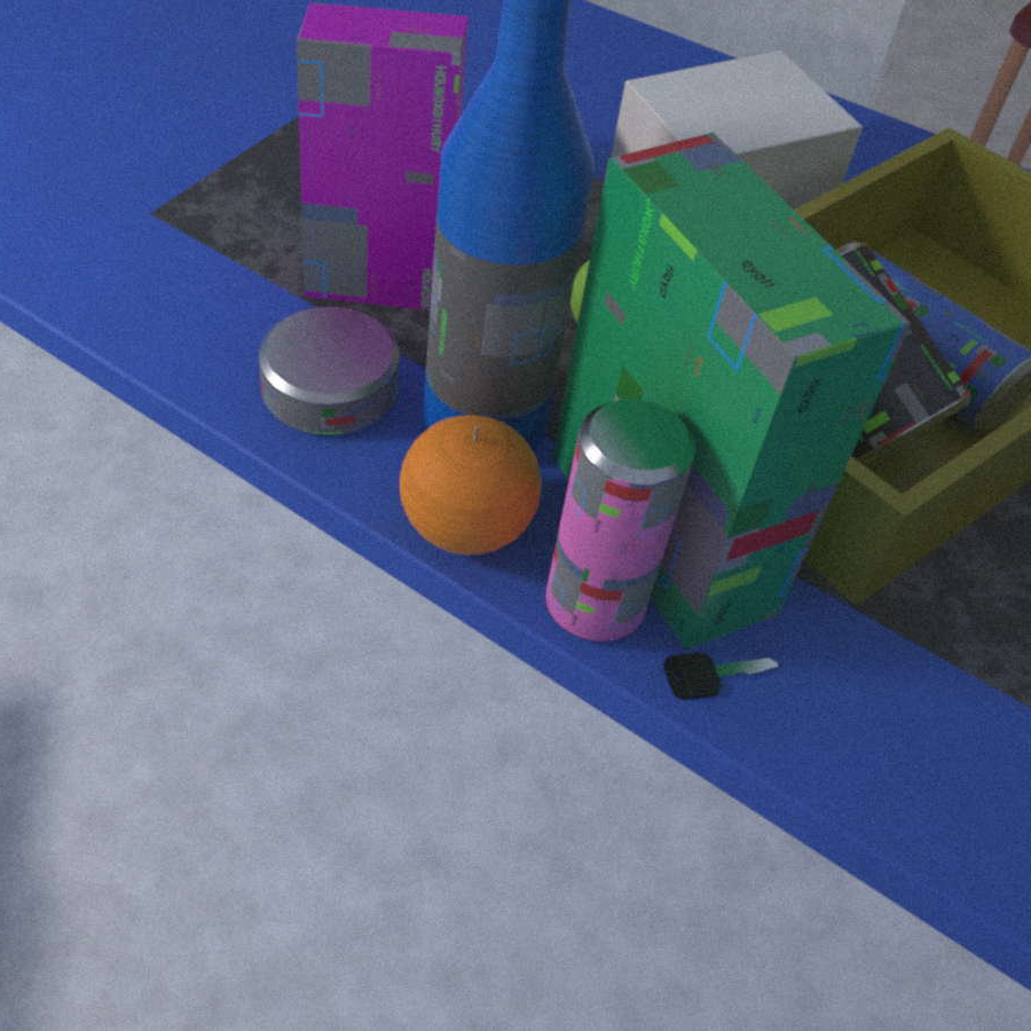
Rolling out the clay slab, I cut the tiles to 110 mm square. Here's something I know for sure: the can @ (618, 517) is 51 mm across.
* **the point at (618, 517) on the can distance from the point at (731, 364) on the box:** 87 mm
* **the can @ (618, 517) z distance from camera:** 582 mm
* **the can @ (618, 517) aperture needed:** 51 mm
